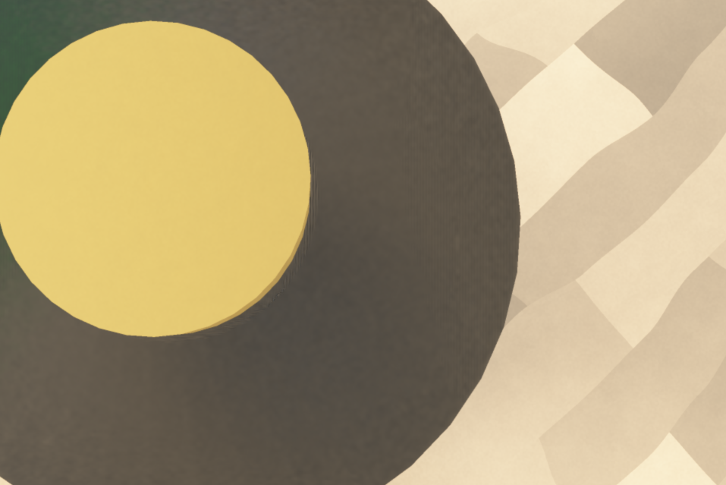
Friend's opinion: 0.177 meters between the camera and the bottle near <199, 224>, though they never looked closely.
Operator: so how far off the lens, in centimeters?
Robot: Its depth is about 17.5 centimetres.
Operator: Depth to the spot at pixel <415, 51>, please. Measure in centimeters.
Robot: I'd say 24 centimetres.
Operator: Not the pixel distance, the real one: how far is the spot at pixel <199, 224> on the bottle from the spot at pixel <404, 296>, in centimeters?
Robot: They're about 5.5 centimetres apart.
